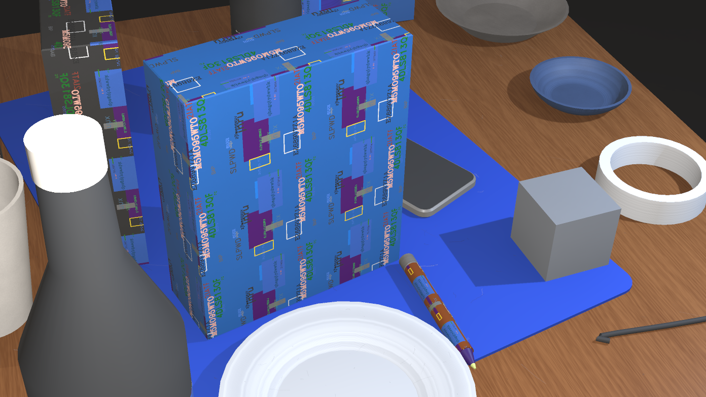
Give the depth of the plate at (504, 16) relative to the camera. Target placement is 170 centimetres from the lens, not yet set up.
About 110.7 centimetres.
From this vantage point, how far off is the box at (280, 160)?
About 66.3 centimetres.
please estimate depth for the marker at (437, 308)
About 73.2 centimetres.
